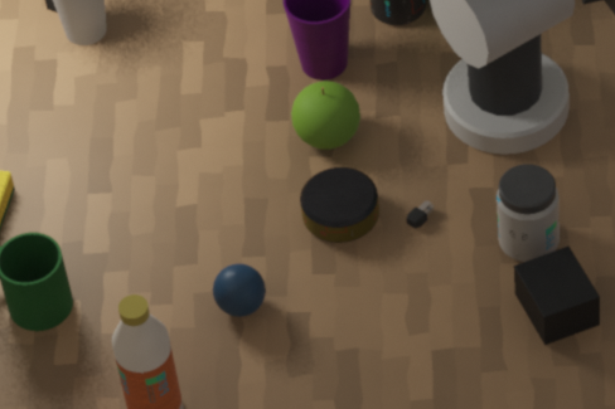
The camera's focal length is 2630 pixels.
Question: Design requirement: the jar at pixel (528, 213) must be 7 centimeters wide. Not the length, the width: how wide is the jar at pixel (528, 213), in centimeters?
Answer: About 6 centimeters.

